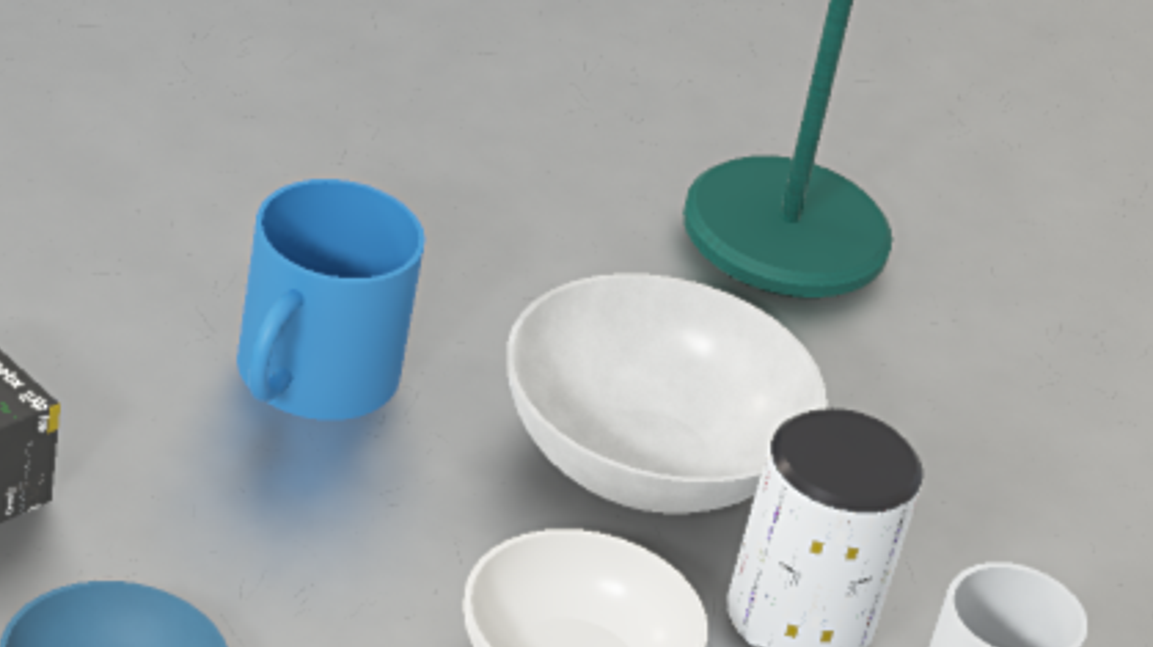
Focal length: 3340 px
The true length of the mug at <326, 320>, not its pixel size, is 0.12m.
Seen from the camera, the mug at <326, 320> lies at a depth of 1.66m.
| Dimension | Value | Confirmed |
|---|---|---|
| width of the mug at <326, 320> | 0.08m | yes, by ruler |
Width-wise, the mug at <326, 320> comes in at 0.08m.
